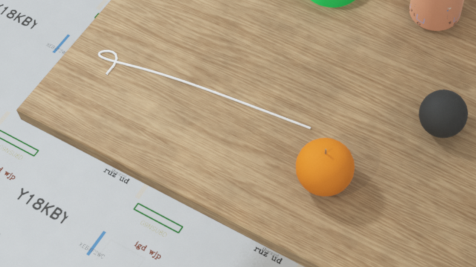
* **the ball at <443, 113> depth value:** 1.184 m
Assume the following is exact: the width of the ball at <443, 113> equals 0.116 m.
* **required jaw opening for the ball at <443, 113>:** 0.116 m
